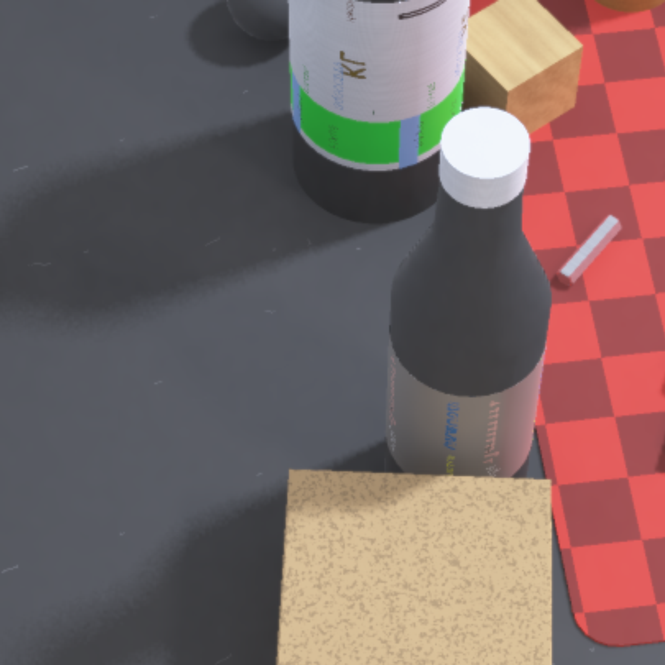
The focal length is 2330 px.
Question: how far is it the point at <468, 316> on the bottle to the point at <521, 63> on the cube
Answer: 24.1 cm

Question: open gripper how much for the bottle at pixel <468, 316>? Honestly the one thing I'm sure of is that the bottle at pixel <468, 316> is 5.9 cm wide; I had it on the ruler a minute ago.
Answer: 5.9 cm

